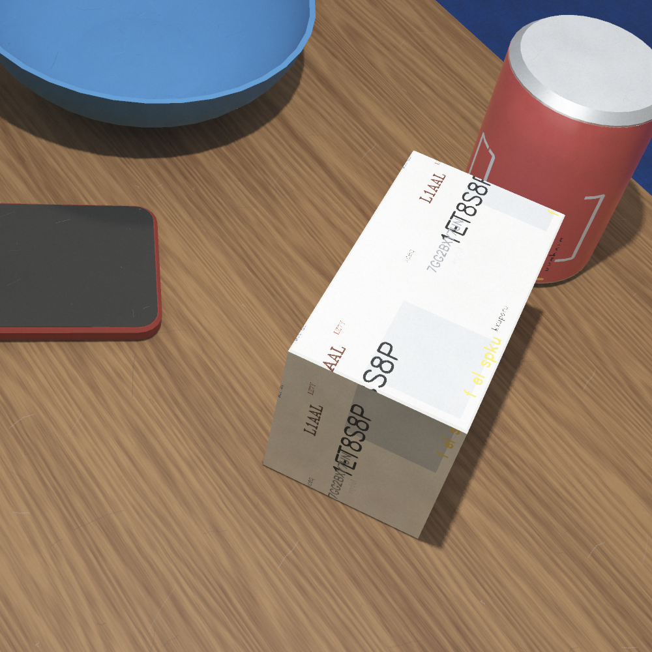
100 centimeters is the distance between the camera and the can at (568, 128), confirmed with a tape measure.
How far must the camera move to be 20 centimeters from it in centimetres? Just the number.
80
